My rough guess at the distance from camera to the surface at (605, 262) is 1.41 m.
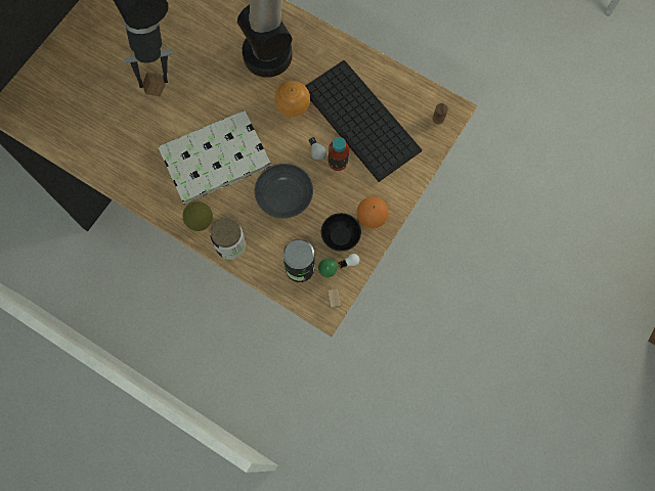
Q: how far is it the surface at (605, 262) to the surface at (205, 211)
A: Approximately 1.57 m
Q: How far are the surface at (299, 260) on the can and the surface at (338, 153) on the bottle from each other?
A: Approximately 0.28 m
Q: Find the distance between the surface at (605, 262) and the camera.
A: Approximately 2.57 m
